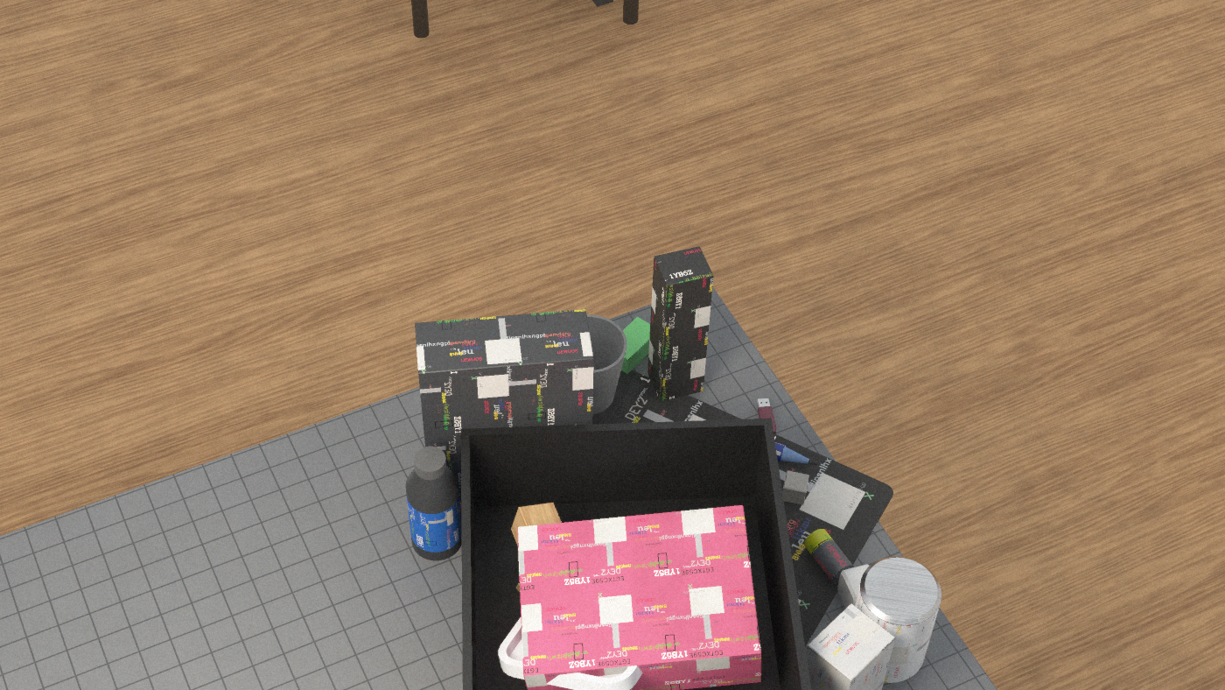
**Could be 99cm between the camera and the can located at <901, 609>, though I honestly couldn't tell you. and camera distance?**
165cm

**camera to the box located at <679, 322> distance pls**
185cm

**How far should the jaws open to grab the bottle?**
5cm

